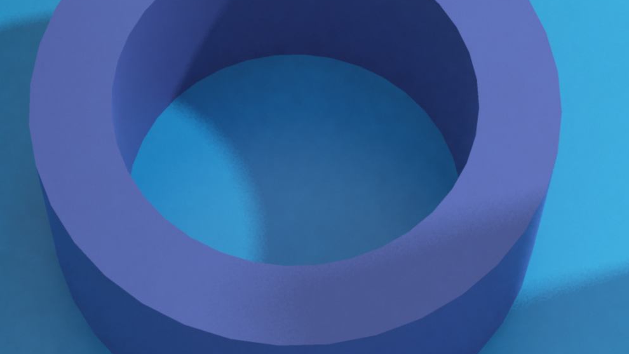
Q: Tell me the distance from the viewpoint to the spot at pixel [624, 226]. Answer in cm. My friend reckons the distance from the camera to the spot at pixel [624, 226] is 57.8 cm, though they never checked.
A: 47.1
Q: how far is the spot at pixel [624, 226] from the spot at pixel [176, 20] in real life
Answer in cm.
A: 11.1
